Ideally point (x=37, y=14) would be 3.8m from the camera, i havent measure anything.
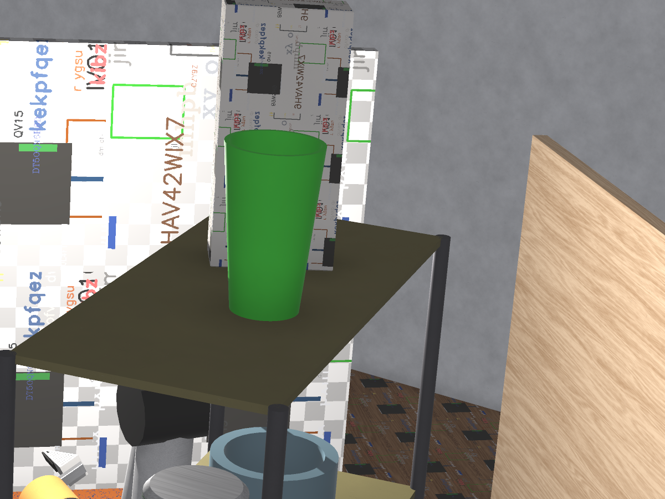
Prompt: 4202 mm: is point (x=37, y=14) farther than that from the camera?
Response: Yes

